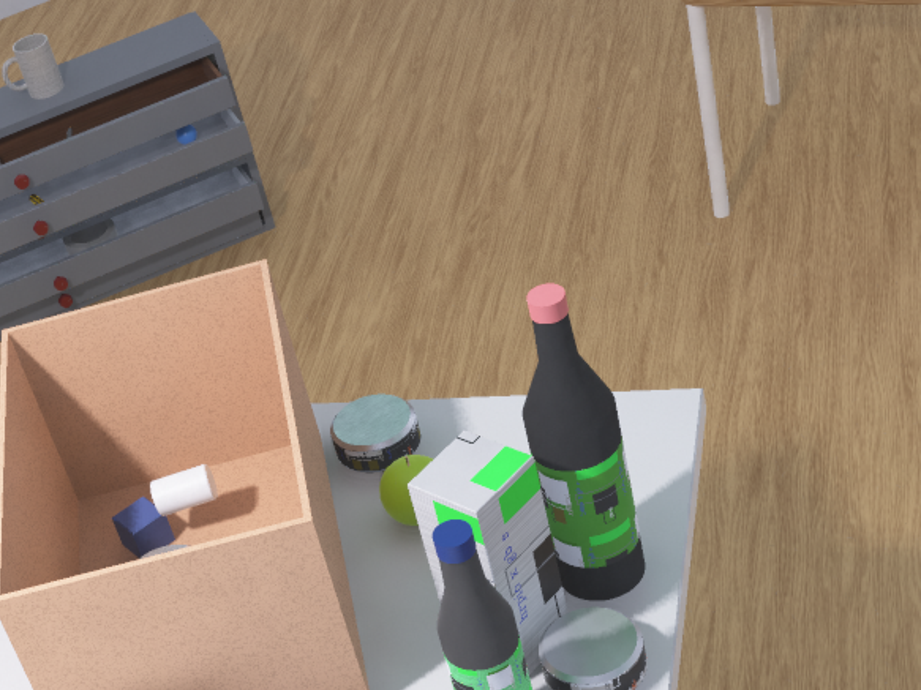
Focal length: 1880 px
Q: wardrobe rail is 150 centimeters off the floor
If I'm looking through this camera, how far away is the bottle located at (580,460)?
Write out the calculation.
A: True size ~ 7.4 cm
Edges: (529, 450), (619, 434)
Size in pixels = sqrt((619 - 529)**2 + (450 - 434)**2) = 91 px
Depth = focal length * true size / size in pixels = 1880 * 7.4 / 91 = 152.9 cm
